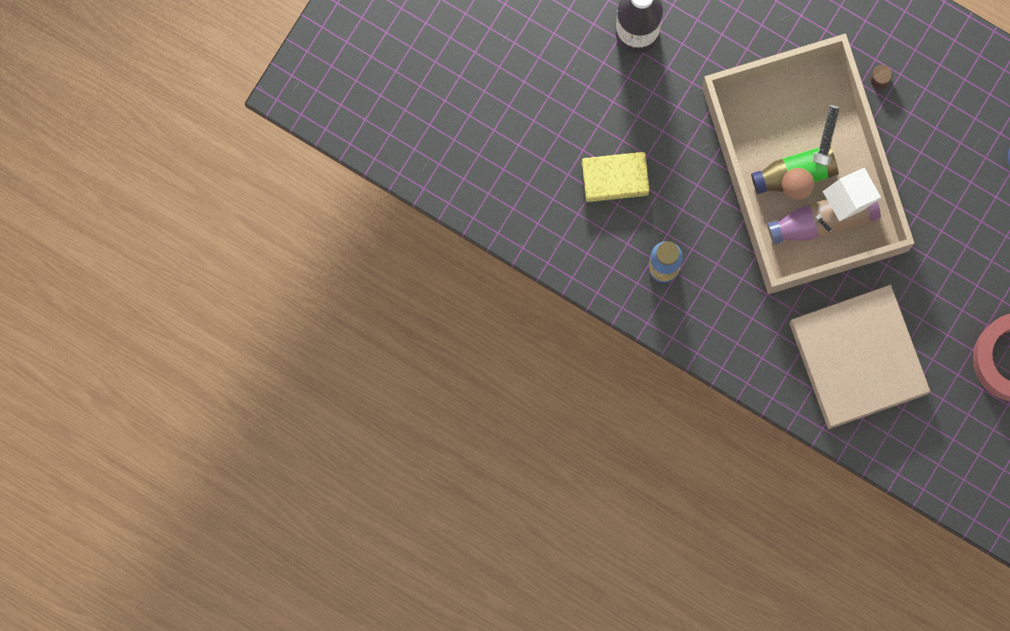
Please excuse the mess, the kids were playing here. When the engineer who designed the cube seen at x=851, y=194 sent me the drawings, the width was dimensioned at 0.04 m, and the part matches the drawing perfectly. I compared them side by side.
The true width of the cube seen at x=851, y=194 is 0.04 m.
